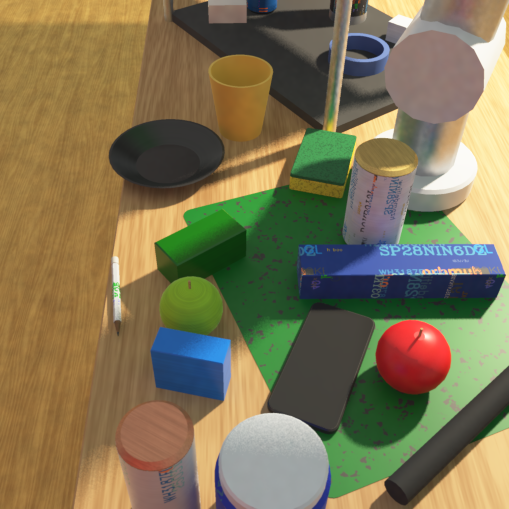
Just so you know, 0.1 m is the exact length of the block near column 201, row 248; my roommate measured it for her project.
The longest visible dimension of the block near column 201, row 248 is 0.1 m.
